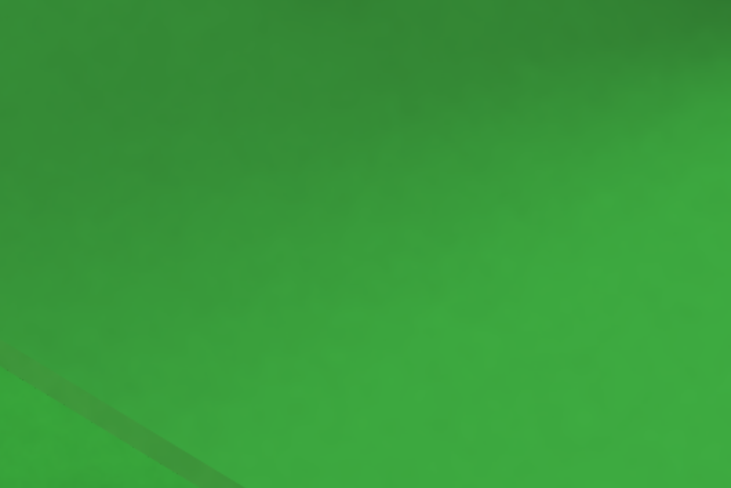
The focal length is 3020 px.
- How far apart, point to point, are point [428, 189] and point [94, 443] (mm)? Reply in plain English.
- The distance is about 281mm.
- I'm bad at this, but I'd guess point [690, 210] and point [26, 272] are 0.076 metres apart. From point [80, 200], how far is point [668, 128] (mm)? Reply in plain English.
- Roughly 69mm in a straight line.
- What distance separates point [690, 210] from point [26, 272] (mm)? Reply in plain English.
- Roughly 77mm in a straight line.
